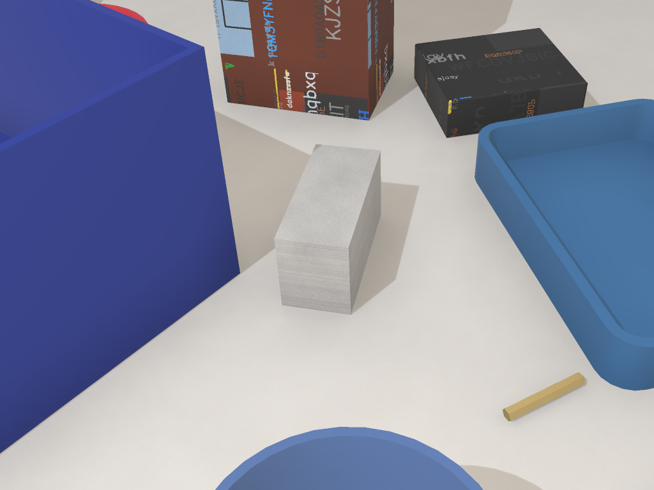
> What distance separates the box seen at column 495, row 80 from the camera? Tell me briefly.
46.7 centimetres or so.
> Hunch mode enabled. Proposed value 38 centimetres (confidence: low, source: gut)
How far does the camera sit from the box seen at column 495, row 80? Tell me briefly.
46.7 centimetres, roughly.
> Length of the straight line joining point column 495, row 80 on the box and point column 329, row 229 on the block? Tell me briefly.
Just about 17.8 centimetres.
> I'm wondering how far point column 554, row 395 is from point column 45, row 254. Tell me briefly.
approx 20.4 centimetres
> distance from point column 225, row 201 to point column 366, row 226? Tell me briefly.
Just about 6.8 centimetres.
